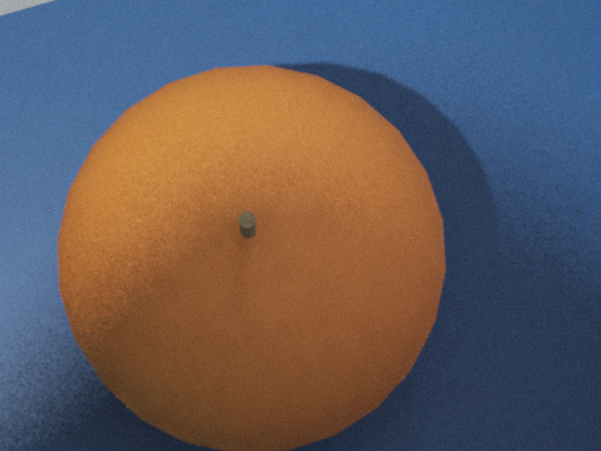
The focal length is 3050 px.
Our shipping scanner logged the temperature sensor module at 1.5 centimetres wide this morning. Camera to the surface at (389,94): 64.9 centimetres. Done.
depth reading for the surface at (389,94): 64.9 centimetres.
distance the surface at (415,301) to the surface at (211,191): 4.6 centimetres.
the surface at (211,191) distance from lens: 57.4 centimetres.
